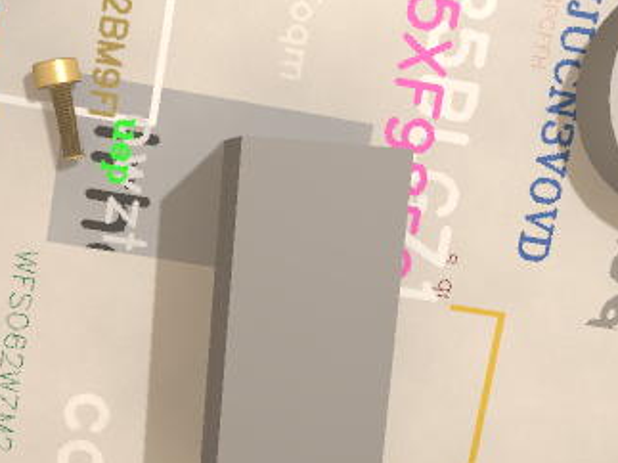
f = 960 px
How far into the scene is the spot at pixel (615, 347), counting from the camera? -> Around 27.5cm
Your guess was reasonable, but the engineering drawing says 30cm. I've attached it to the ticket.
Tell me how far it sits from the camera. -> 30cm
